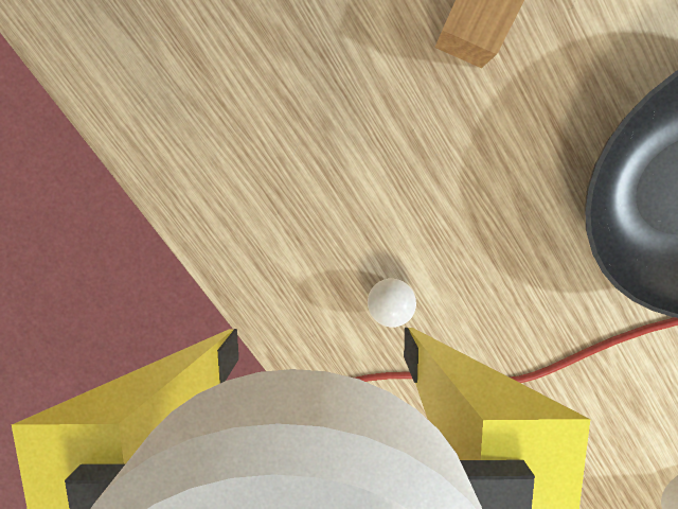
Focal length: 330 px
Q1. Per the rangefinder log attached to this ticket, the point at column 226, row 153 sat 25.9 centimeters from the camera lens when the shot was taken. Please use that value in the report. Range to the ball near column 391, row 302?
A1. 23.8 centimeters

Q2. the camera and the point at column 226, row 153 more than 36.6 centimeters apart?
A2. No

